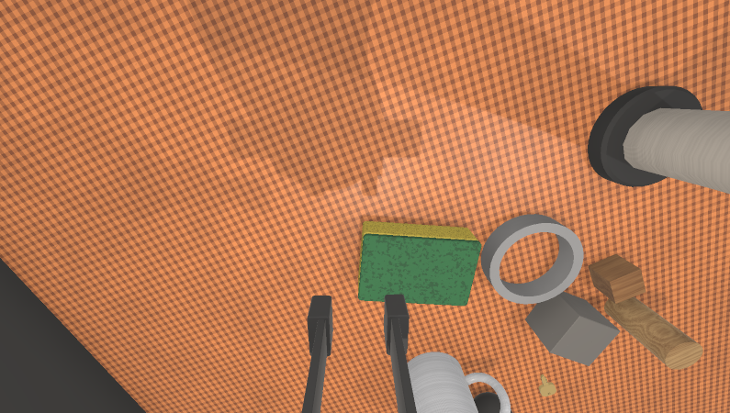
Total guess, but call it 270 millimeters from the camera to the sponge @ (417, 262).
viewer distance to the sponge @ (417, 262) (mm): 290
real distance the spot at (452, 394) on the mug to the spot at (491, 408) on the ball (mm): 87
